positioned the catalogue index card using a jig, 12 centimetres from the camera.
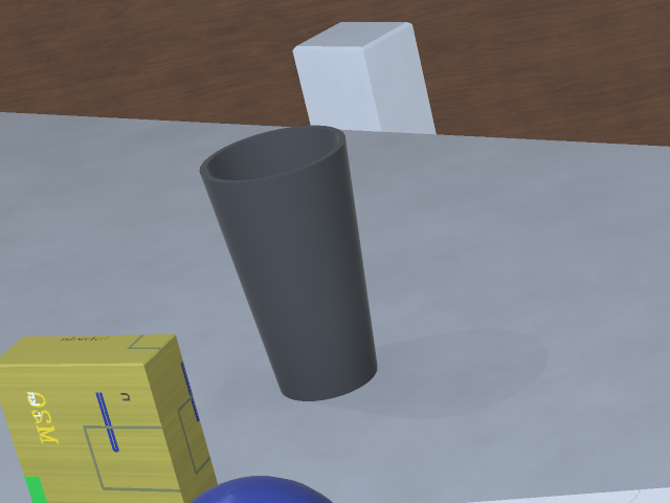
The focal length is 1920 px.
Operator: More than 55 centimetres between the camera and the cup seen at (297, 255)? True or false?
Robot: True.
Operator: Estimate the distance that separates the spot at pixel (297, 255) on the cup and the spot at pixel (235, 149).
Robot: 7 centimetres.
